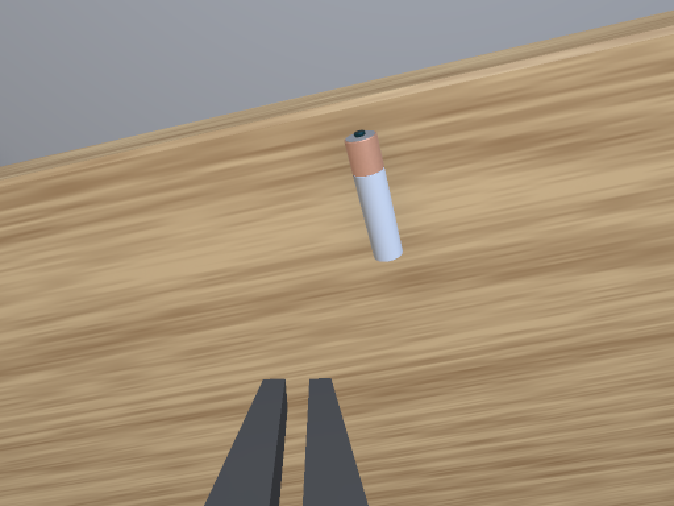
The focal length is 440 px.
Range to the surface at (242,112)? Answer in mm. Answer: 161 mm
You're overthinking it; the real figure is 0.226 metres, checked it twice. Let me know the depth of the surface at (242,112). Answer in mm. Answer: 226 mm
